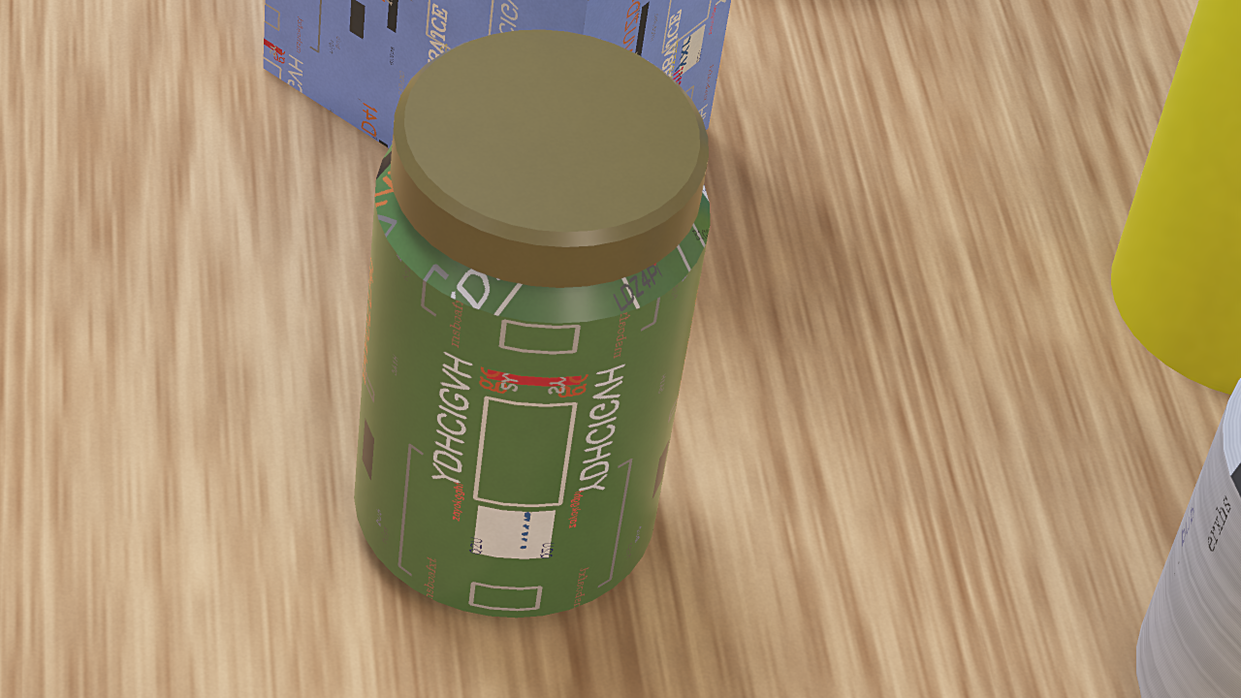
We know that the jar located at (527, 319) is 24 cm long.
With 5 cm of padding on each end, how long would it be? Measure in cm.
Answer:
34 cm
